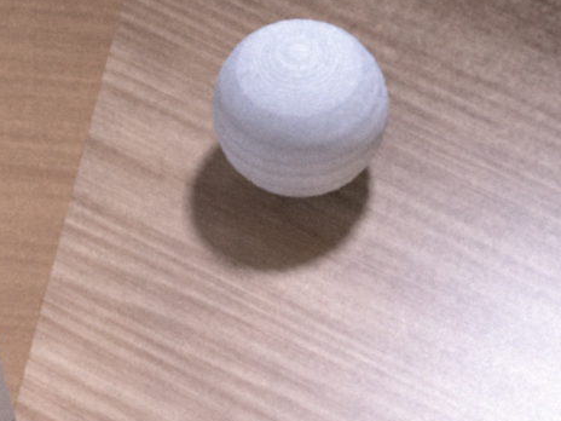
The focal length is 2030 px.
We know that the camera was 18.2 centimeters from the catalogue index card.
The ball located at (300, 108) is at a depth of 62.2 centimeters.
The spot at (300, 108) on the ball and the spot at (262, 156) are 2 centimeters apart.
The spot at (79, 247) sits 65.6 centimeters from the camera.
